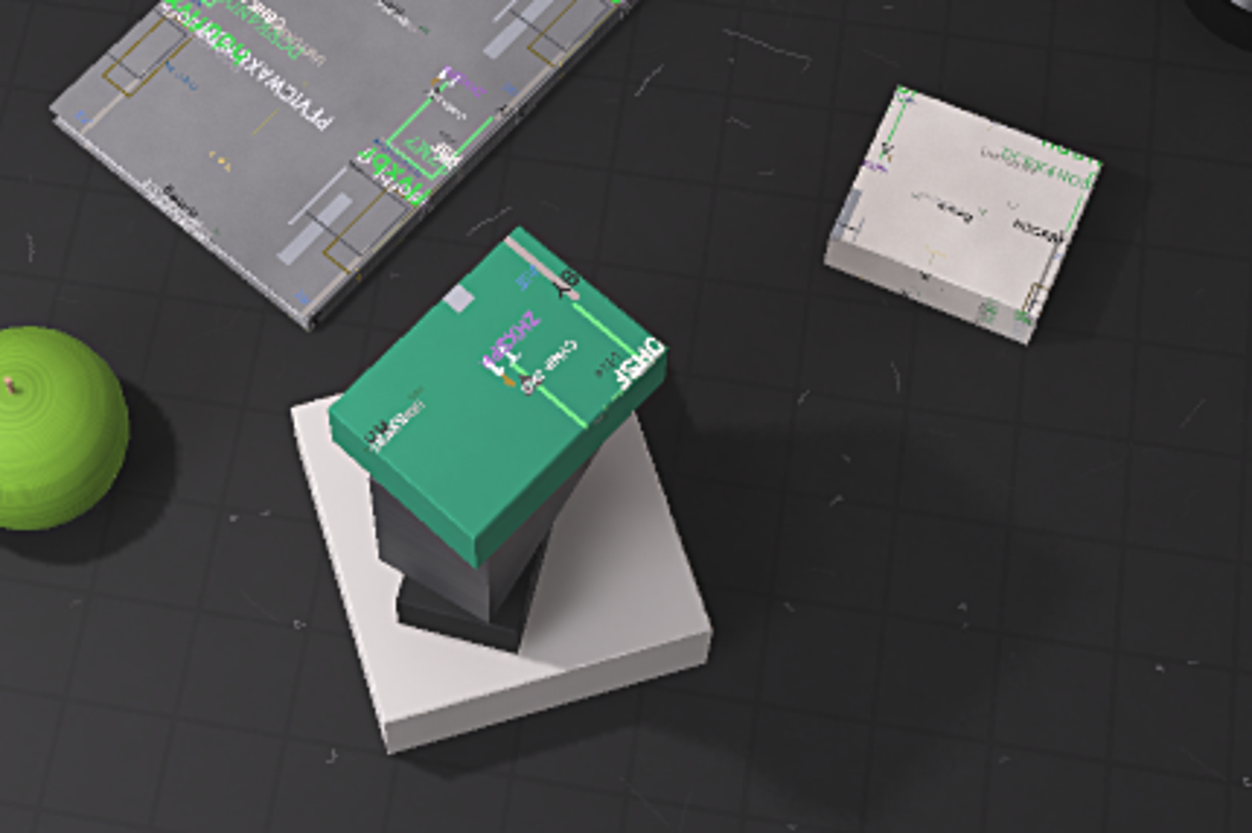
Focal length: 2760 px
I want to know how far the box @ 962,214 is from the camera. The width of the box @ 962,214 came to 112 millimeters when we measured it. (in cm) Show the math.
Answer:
Real size ~ 11.2 cm (given)
Edge pixels: (859, 171), (1065, 253)
Size in pixels = sqrt((1065 - 859)**2 + (253 - 171)**2) = 222 px
Depth = focal length * real size / size in pixels = 2760 * 11.2 / 222 = 139.2 cm
